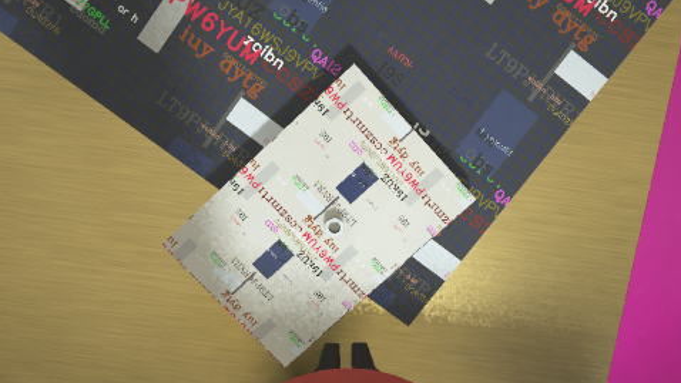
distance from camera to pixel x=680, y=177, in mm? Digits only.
1234
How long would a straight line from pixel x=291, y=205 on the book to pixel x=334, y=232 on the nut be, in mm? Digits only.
37
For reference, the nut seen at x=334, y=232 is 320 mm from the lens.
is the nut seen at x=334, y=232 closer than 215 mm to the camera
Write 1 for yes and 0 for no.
0
